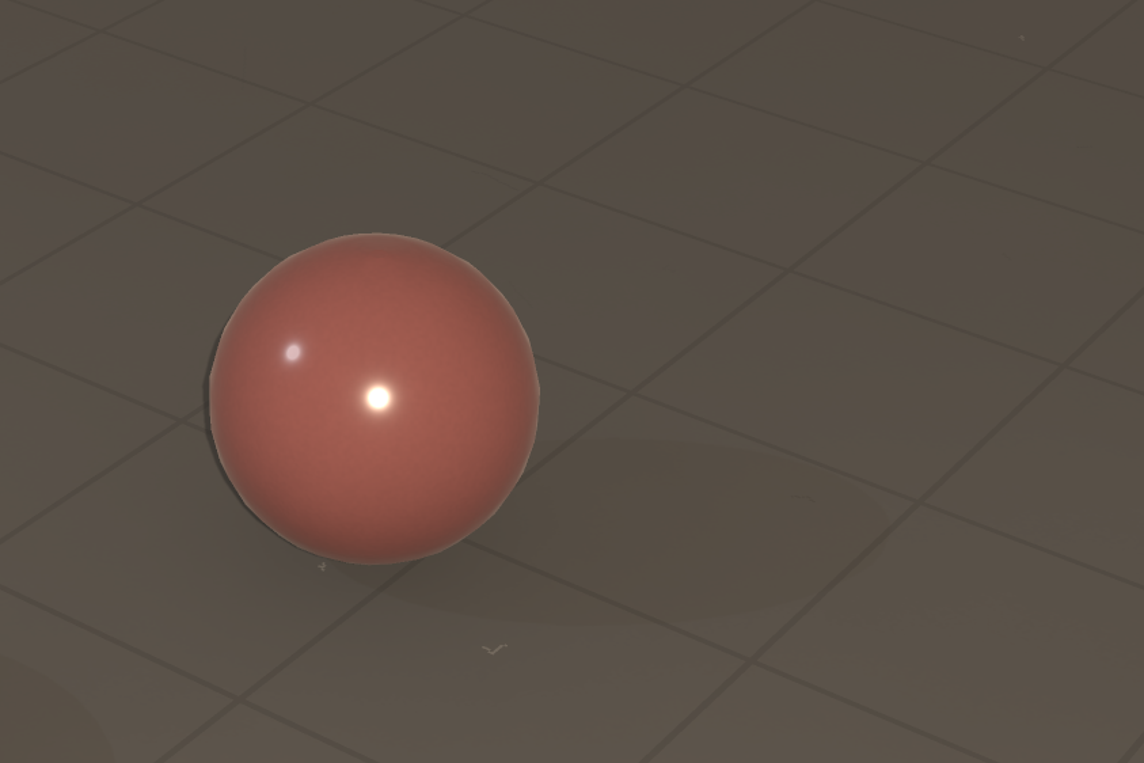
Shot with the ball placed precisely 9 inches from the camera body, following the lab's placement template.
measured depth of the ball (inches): 9
